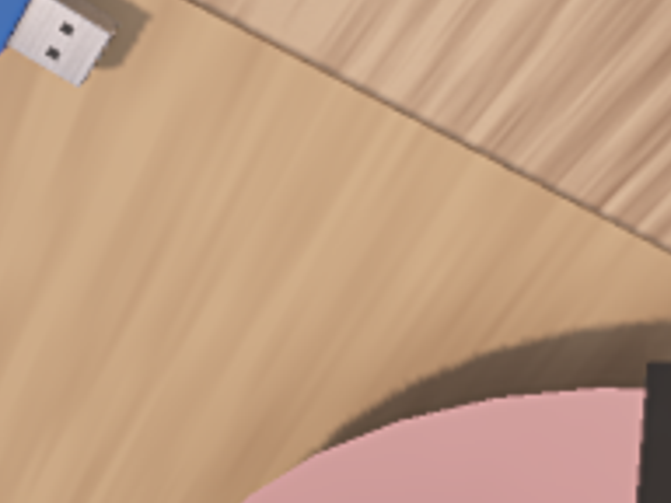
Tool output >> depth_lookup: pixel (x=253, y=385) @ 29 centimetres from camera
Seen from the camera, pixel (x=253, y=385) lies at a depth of 29 centimetres.
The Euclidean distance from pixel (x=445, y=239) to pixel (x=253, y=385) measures 6.8 centimetres.
